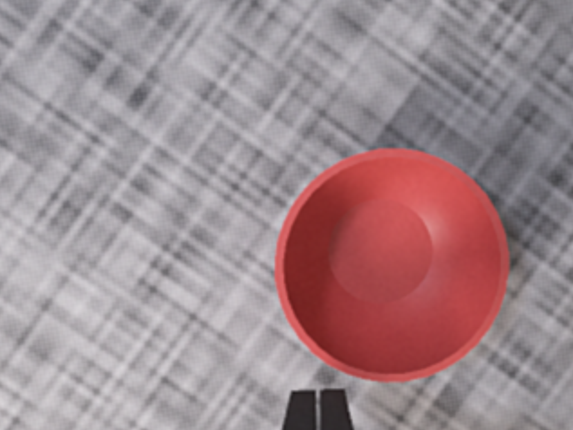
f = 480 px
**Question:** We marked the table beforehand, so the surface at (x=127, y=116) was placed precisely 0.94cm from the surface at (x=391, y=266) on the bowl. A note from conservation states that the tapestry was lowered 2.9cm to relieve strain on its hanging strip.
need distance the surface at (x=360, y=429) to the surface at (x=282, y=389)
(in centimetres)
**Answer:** 3.8cm.

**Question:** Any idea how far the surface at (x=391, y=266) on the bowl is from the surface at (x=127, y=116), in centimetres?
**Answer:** 0.94cm can't be right. It looks like about 12.7cm.

